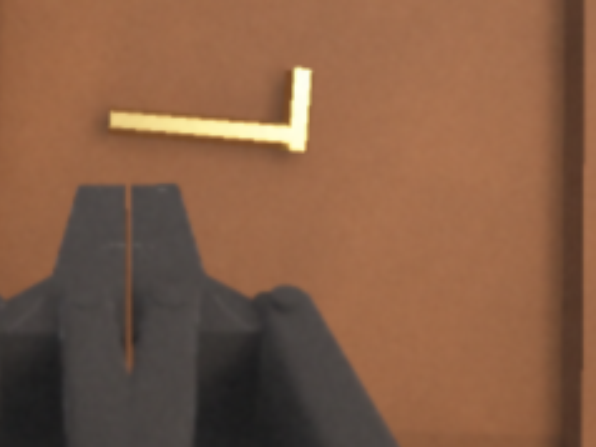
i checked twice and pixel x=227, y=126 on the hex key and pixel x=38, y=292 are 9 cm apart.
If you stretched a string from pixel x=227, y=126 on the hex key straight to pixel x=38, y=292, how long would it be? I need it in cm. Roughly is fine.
9 cm
